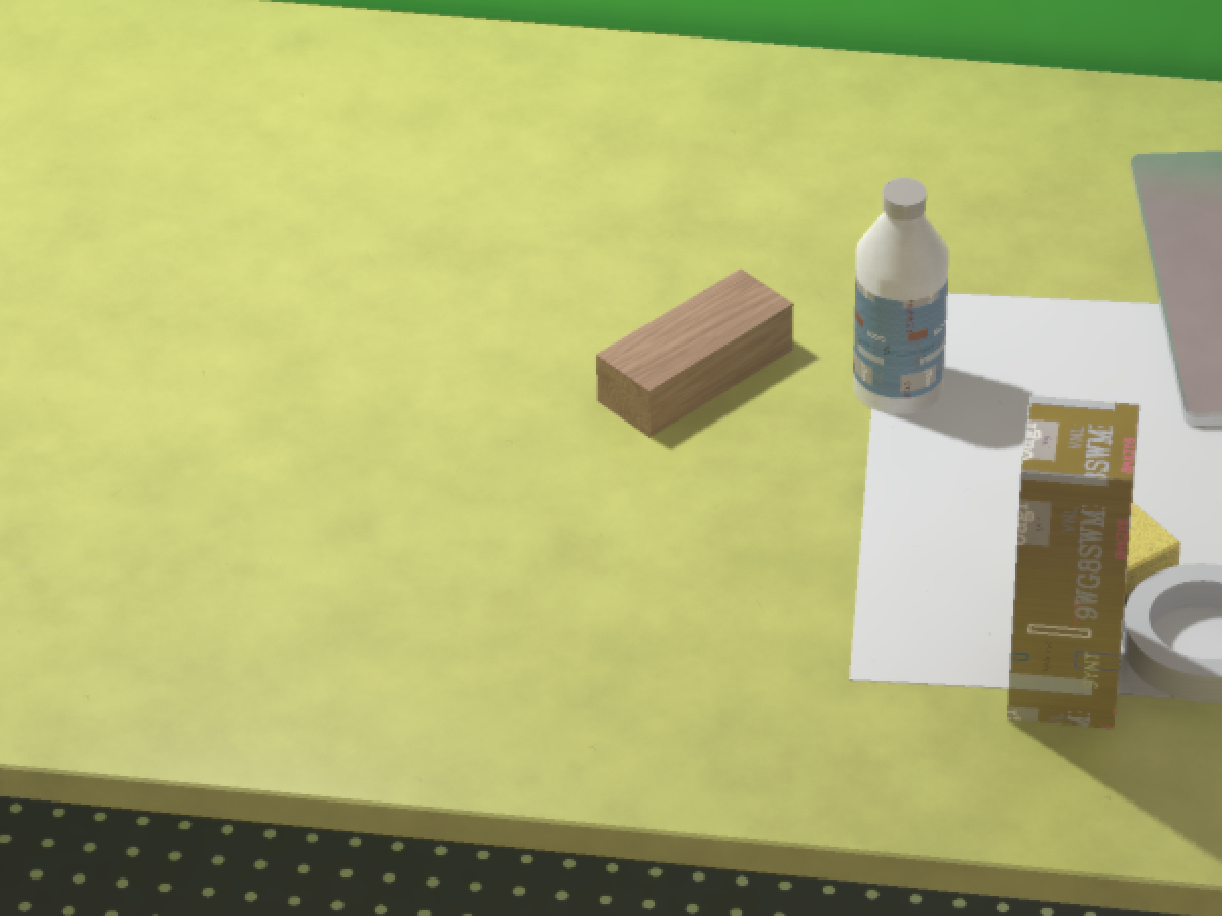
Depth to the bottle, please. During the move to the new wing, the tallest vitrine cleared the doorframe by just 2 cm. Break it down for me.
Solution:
True size ≈ 6.3 cm
Opposite edges: (857, 295), (948, 298)
Apparent size = √((948 - 857)² + (298 - 295)²) = 91 px
Focal length ≈ 4590 px
Depth = focal length · true size / apparent size = 4590 · 6.3 / 91 = 317.8 cm
